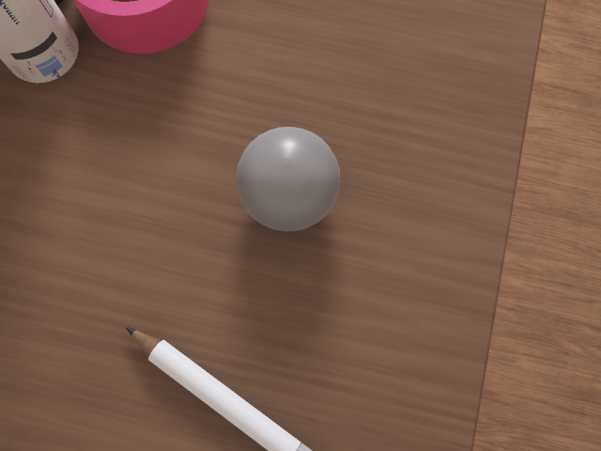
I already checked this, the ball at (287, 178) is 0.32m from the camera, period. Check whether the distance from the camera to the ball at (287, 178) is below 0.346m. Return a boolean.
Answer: True
